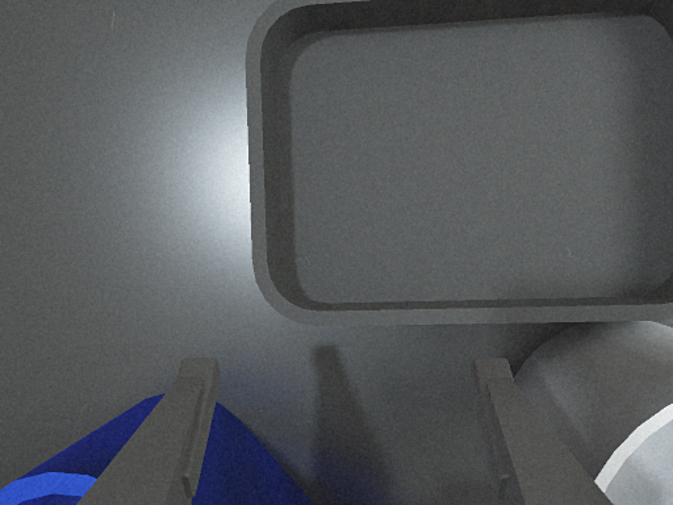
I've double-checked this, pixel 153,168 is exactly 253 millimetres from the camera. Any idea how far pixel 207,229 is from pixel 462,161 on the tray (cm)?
10.6

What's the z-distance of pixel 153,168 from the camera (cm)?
25.3

